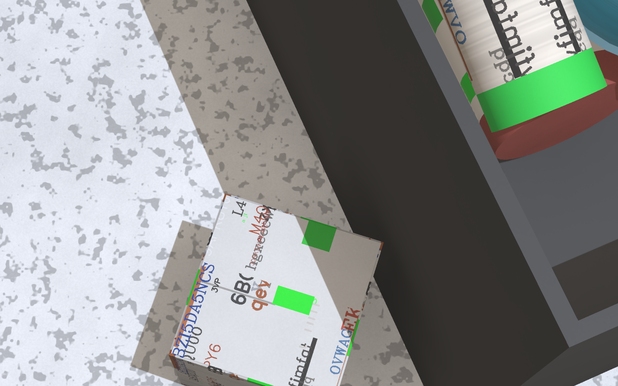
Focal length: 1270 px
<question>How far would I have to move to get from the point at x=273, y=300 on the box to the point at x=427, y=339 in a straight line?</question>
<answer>0.063 metres.</answer>
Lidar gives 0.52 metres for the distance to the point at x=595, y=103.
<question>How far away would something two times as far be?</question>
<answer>1.04 metres.</answer>
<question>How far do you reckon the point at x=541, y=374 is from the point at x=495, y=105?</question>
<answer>0.121 metres.</answer>
